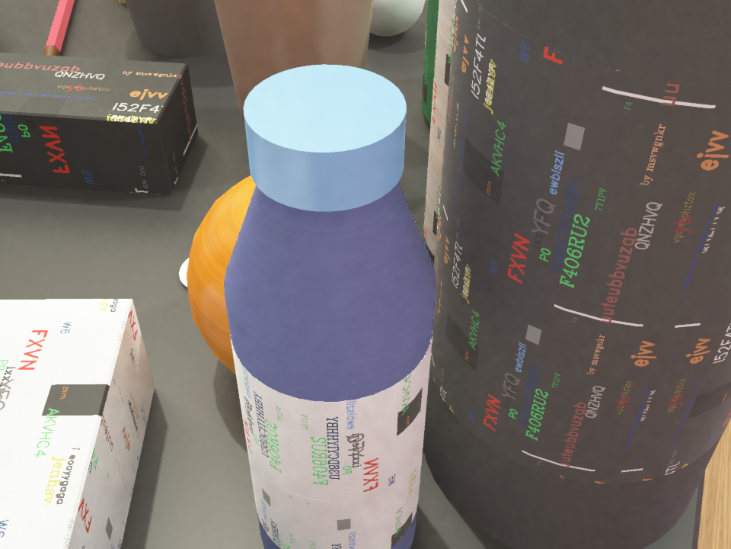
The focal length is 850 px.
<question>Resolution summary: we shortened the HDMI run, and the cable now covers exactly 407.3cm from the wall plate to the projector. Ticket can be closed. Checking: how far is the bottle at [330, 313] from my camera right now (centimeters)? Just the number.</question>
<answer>16.6</answer>
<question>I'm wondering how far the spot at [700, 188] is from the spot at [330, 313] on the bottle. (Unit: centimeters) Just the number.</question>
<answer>7.2</answer>
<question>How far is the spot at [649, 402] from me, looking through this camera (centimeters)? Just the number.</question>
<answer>19.5</answer>
